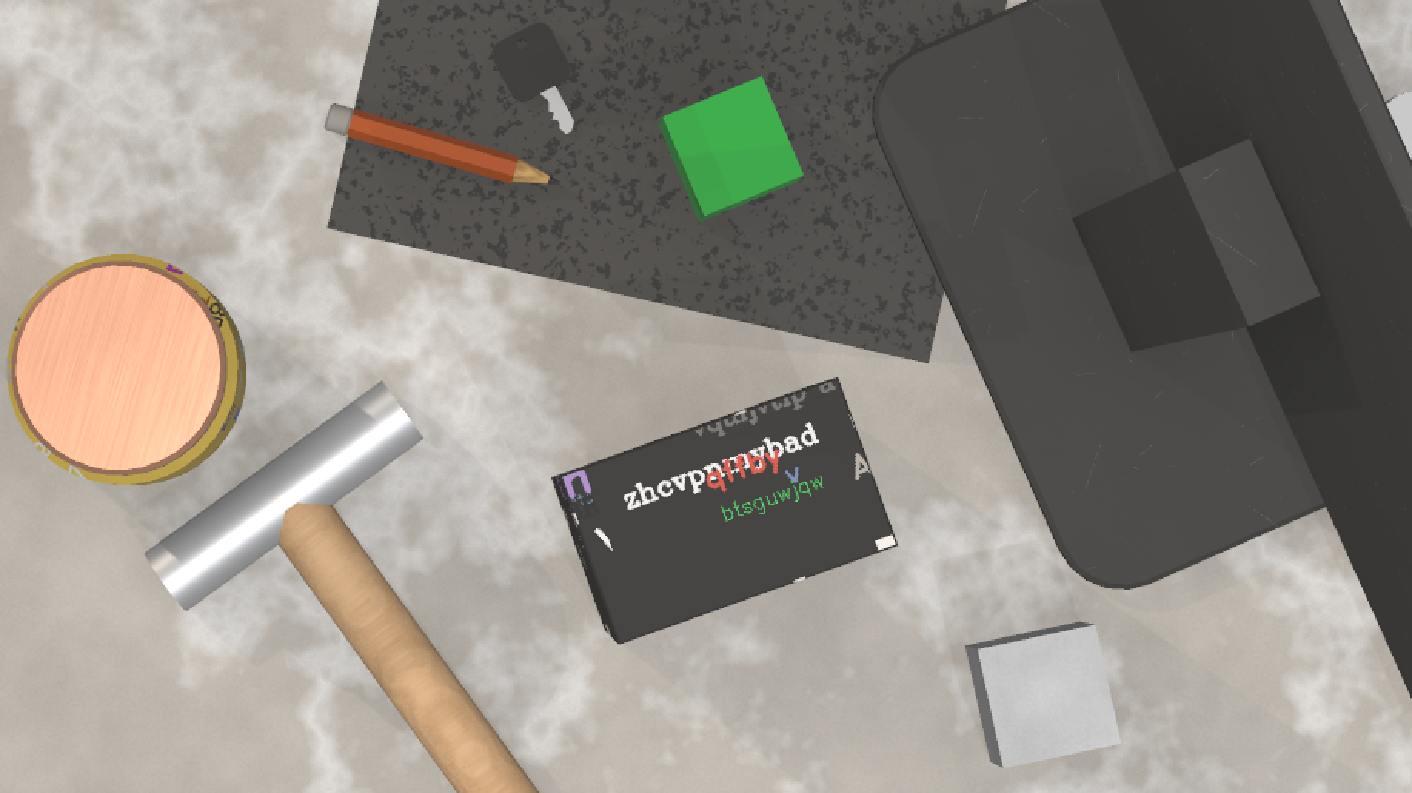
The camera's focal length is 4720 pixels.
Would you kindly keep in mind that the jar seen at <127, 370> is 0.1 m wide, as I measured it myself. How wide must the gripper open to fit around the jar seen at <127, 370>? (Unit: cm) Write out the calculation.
True span ≈ 10.0 cm (your figure)
There's nothing to calculate: the width is 10.0 cm.
